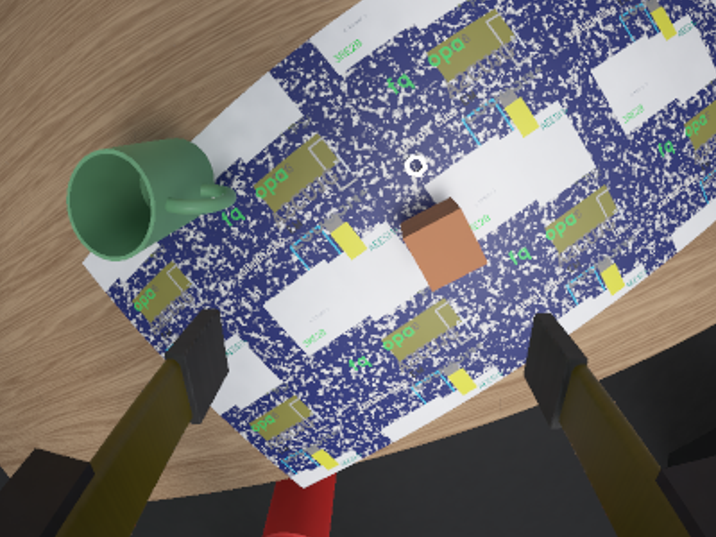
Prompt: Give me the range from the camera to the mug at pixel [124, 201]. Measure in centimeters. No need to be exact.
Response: 32 cm.

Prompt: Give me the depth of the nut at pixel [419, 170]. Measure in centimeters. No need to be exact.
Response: Depth: 33 cm.

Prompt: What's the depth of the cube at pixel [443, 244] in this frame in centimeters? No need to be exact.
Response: Estimated at 31 cm.

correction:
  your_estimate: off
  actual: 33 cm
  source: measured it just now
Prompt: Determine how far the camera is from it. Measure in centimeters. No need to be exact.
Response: 33 cm, going by the figure you gave.

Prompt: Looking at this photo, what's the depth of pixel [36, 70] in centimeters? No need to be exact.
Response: 34 cm from the camera.

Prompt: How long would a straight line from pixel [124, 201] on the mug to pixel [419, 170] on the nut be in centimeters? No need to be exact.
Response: It comes to 26 cm.

